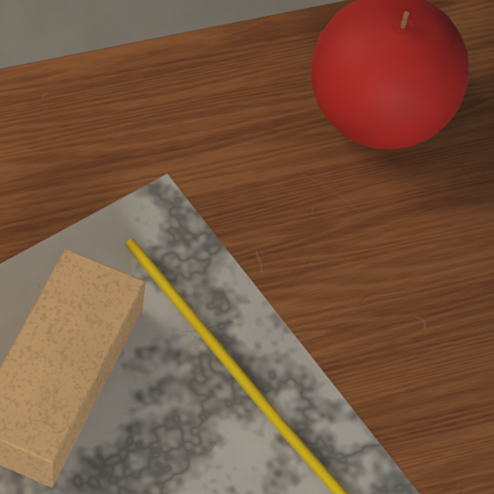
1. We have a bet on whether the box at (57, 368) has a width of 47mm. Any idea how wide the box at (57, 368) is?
It's about 48mm across.
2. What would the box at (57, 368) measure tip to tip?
About 109mm, I think.
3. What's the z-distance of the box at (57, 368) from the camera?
811mm or so.
